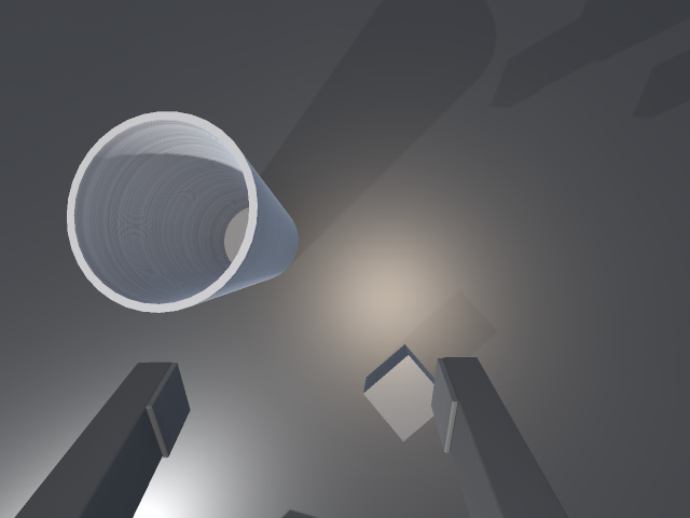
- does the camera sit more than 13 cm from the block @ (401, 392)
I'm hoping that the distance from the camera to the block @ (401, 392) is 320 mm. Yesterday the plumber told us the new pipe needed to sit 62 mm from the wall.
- Yes.
